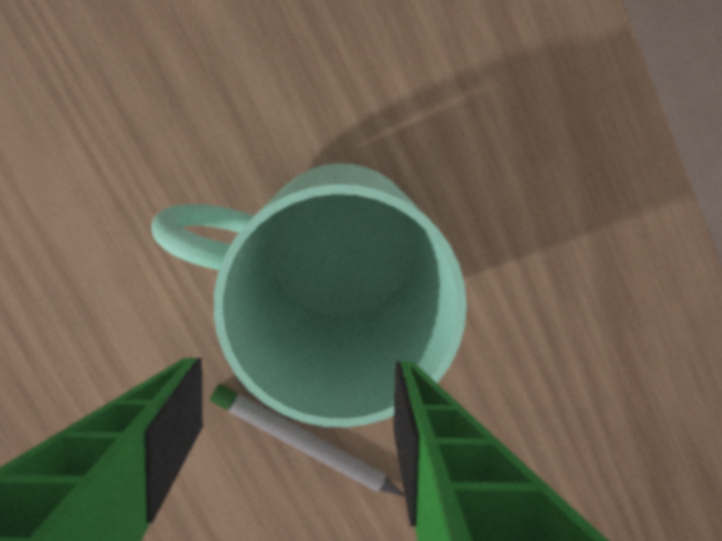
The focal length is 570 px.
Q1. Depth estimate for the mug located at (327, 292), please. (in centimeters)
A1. Close to 30.2 cm.

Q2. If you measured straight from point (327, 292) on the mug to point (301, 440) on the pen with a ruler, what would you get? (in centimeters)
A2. 8.3 cm or so.

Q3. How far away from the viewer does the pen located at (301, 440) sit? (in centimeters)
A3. Around 31.6 cm.

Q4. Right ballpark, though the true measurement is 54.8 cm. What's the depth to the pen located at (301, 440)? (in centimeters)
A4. I'll go with the given 54.8 cm.

